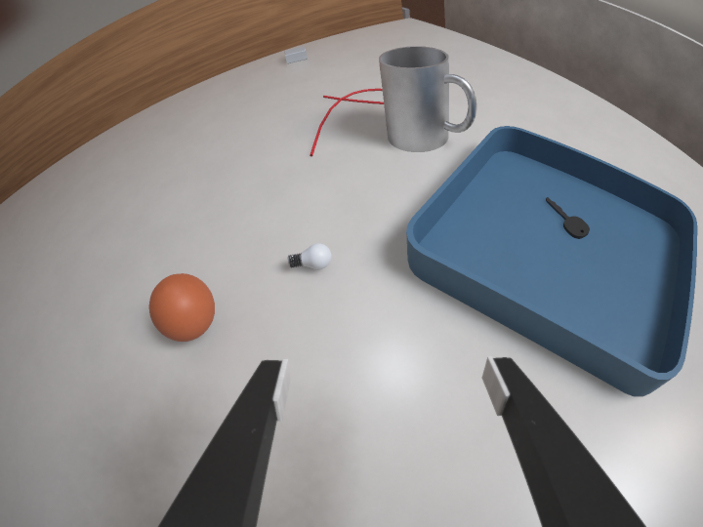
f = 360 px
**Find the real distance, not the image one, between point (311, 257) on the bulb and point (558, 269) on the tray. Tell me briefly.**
Just about 21.1 centimetres.

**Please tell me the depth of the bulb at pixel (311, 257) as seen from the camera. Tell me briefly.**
The camera is 30.1 centimetres from the bulb at pixel (311, 257).

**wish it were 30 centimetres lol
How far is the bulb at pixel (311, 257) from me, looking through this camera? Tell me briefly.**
Roughly 30.1 centimetres.

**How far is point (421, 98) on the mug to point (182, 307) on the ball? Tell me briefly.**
approx 30.4 centimetres

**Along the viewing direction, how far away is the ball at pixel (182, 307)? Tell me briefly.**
About 25.1 centimetres from the camera.

